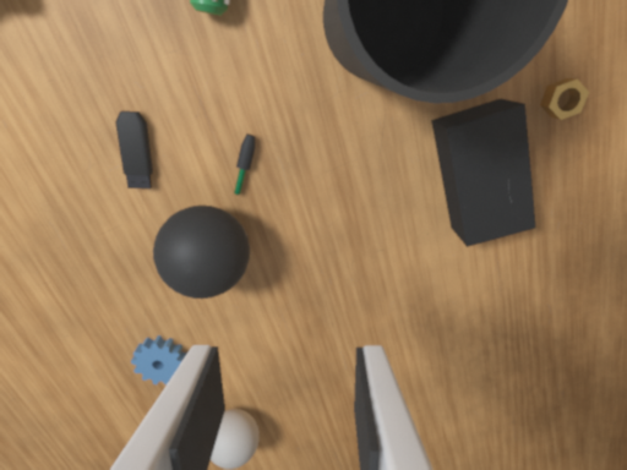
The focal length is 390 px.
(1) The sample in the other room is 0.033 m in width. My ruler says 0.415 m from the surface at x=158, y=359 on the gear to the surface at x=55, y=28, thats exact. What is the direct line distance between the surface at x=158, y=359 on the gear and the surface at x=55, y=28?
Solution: 0.415 m.
